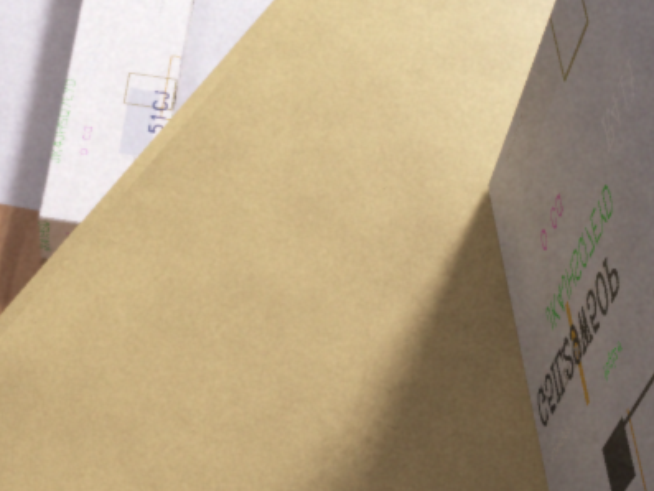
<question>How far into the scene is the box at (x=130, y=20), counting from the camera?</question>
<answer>81 cm</answer>
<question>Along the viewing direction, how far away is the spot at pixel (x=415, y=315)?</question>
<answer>52 cm</answer>
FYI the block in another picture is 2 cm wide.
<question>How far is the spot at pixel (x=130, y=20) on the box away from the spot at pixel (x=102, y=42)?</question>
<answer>1.6 cm</answer>
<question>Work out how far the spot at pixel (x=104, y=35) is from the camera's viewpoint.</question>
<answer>80.5 cm</answer>
